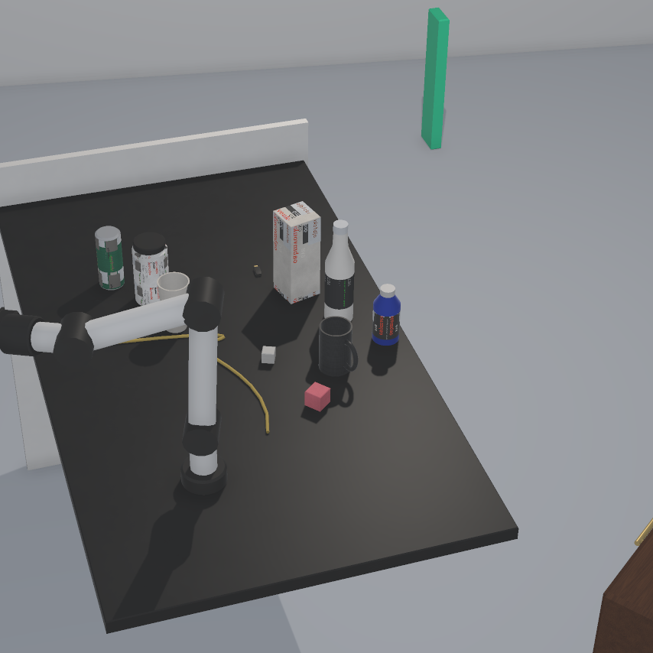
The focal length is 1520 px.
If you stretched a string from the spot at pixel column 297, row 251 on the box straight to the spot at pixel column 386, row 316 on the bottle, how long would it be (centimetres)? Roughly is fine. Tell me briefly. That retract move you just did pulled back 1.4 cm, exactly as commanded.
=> Looks like 24 cm.
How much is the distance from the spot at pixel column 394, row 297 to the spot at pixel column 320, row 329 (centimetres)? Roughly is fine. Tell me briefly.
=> 18 cm or so.
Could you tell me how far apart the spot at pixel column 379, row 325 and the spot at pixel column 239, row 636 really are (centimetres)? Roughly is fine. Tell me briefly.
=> 91 cm or so.
